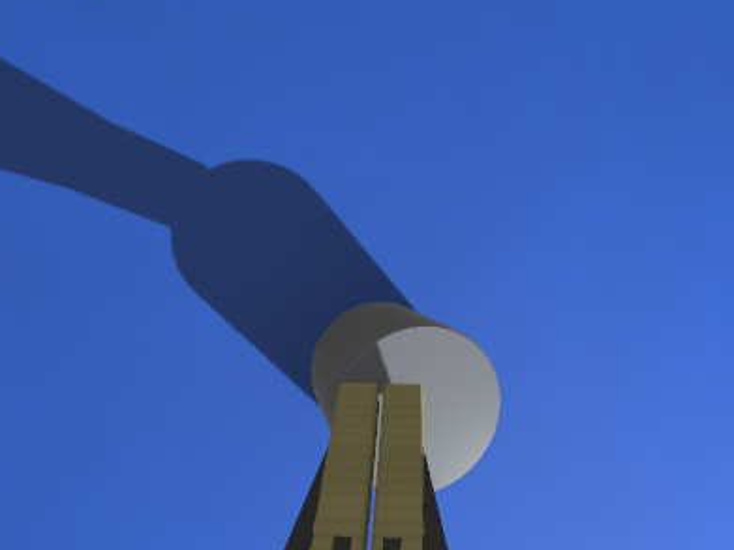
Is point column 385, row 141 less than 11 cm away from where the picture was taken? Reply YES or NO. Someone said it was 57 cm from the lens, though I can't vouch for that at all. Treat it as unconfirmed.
NO
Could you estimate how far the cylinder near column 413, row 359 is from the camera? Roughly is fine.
Roughly 10 cm
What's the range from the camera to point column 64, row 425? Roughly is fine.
Roughly 13 cm
